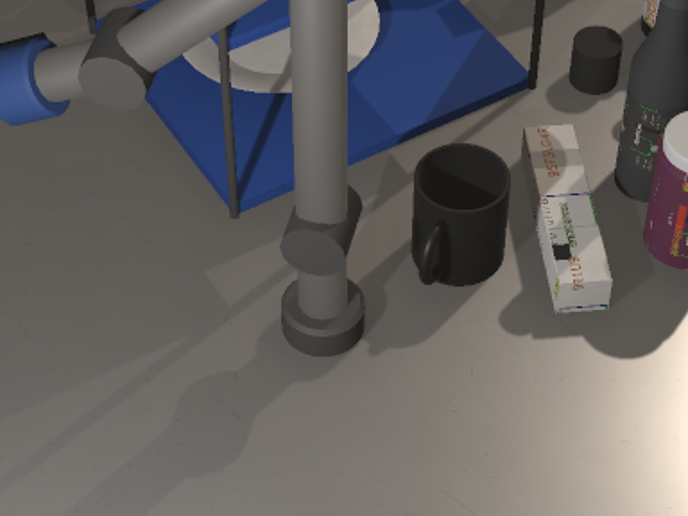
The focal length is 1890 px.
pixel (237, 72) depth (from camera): 1.78m.
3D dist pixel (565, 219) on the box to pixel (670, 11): 0.2m.
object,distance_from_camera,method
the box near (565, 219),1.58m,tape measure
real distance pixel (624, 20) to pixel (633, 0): 0.03m.
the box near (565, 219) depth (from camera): 1.58m.
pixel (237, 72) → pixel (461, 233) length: 0.31m.
